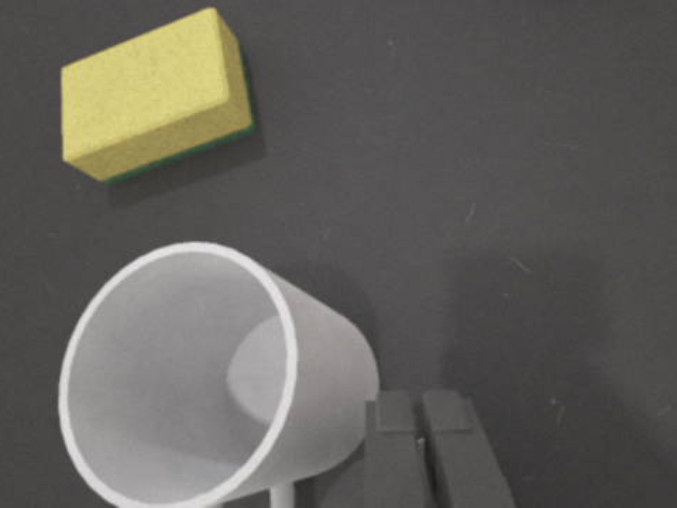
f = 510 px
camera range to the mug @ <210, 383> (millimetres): 259
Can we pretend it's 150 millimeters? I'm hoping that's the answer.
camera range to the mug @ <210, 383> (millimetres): 259
